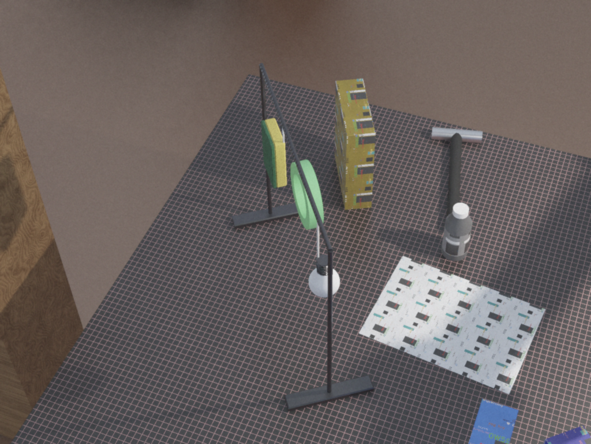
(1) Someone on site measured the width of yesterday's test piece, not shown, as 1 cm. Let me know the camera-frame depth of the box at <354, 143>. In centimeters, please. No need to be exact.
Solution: 192
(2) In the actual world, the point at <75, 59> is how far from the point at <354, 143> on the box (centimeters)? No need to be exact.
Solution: 194
